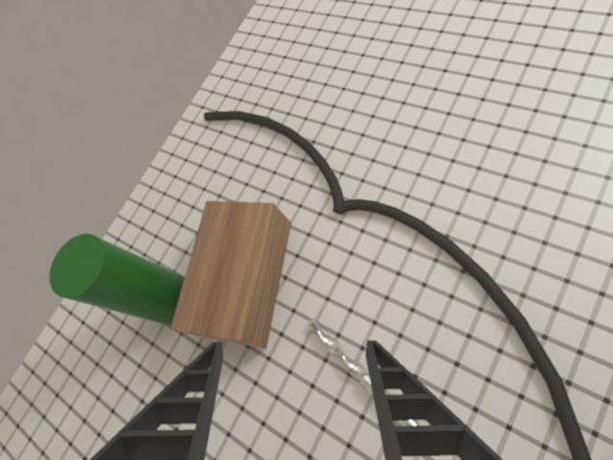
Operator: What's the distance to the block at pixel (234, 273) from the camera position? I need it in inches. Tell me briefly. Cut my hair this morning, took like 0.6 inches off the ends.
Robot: Roughly 8.7 inches from the viewpoint.
